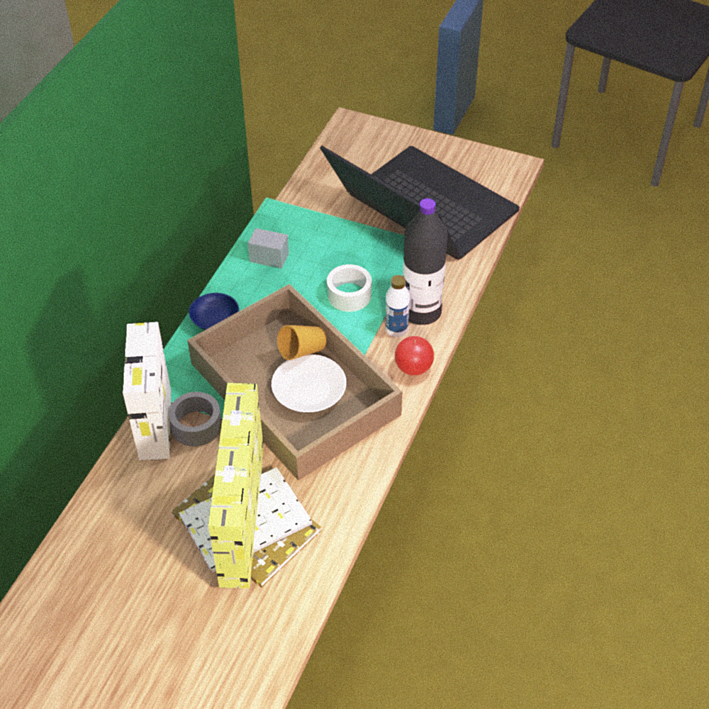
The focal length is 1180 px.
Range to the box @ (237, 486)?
about 6.6 feet

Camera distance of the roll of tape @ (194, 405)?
about 7.8 feet

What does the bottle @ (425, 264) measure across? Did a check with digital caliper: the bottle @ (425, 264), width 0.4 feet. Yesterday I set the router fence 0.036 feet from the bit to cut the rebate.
0.4 feet

